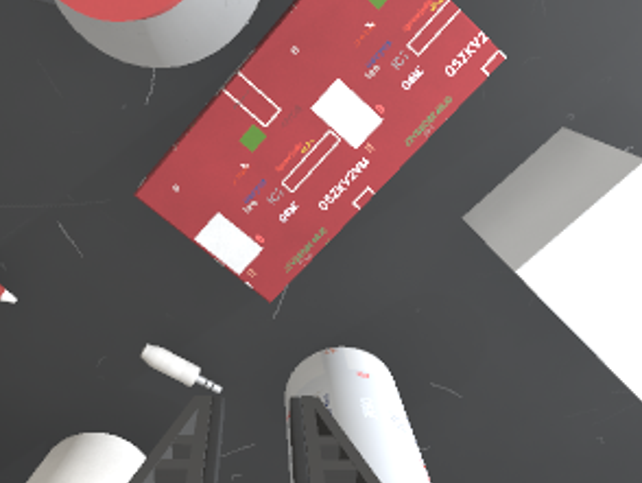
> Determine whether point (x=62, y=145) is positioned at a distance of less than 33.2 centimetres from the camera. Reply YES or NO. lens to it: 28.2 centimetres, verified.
YES
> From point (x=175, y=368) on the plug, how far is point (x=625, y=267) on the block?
20.6 centimetres
